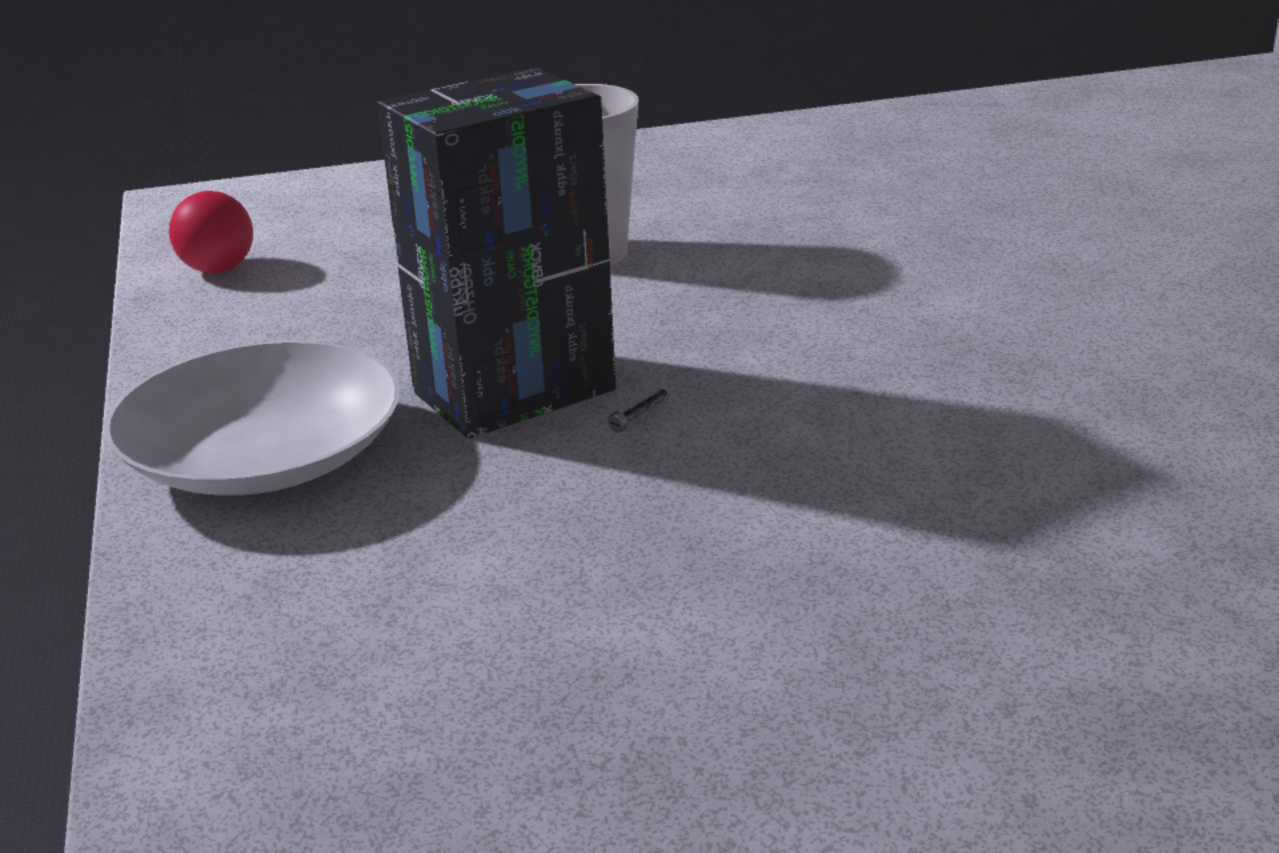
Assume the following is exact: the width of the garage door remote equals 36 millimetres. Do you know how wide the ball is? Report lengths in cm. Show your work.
Depth: about 105.7 cm
Edge pixels: (169, 231), (252, 231)
Size in pixels = 252 - 169 = 83 px
Focal length: about 1550 px
True size = depth * size in pixels / focal length = 105.7 * 83 / 1550 = 5.7 cm
